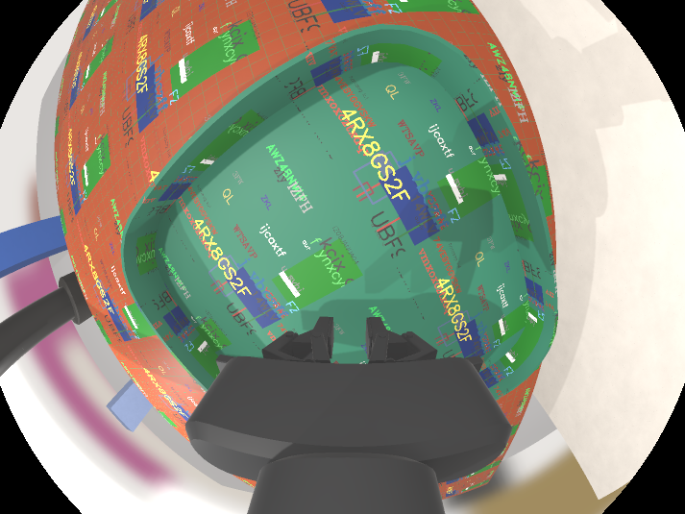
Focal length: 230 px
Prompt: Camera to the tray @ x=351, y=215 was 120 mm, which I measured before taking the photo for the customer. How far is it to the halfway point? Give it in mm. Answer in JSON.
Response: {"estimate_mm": 60}

